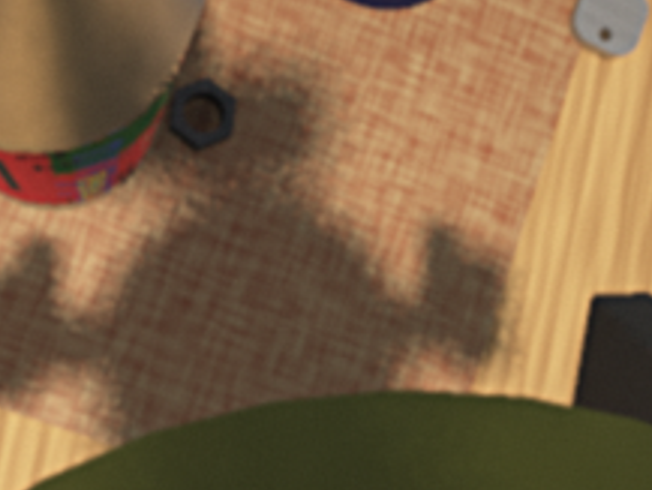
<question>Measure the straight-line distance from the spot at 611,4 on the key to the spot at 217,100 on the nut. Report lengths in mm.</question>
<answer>approx. 120 millimeters</answer>
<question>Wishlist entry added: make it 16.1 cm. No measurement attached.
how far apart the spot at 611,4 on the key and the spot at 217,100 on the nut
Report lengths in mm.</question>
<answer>approx. 120 millimeters</answer>
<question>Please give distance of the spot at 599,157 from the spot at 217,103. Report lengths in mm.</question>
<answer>approx. 115 millimeters</answer>
